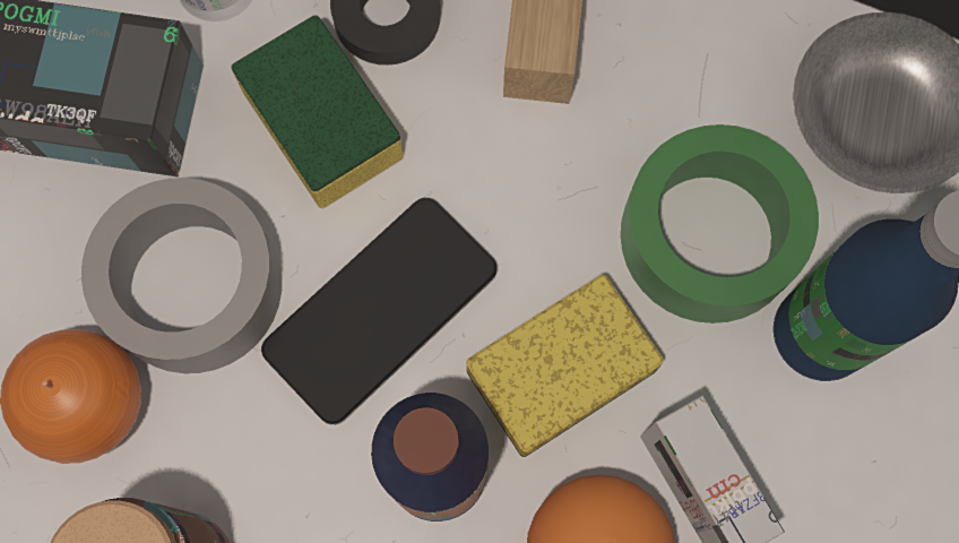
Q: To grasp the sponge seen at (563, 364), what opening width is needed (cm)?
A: 6.4 cm
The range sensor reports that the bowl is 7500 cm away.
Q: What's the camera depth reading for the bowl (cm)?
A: Roughly 77.8 cm. The 7500 cm figure must have the wrong number or unit.
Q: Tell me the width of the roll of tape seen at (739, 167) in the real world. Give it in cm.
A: 11.7 cm
